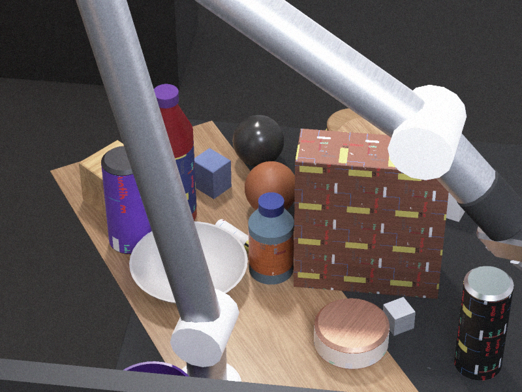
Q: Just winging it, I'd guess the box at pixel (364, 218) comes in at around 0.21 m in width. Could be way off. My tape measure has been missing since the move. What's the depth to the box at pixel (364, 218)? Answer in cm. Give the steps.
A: Actual span ≈ 17.0 cm
Edges: (294, 207), (445, 219)
Span in the image = √((445 − 294)² + (219 − 207)²) = 151 px
Focal length ≈ 1450 px
Distance from the camera = focal length × actual span ÷ span in the image = 1450 × 17.0 ÷ 151 = 163.2 cm
